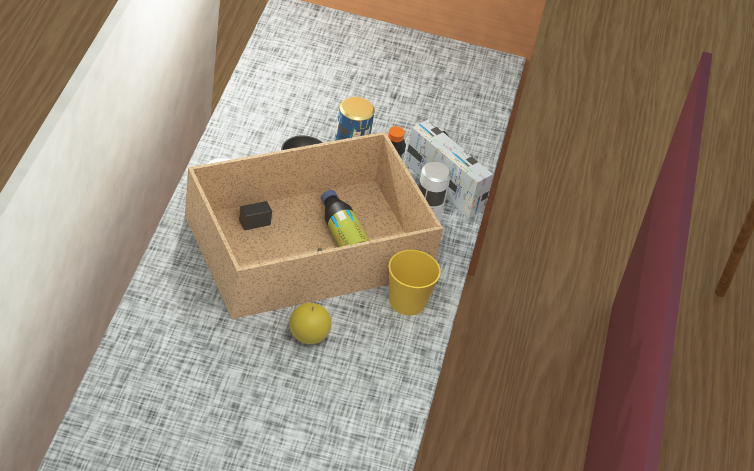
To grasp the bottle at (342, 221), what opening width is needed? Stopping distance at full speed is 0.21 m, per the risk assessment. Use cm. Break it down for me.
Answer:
Depth ~ 284.4 cm
Edge pixels: (328, 226), (353, 212)
Span in the image = sqrt((353 - 328)**2 + (226 - 212)**2) = 29 px
Focal length ~ 1580 px
Real span = depth * span in the image / focal length = 284.4 * 29 / 1580 = 5.2 cm
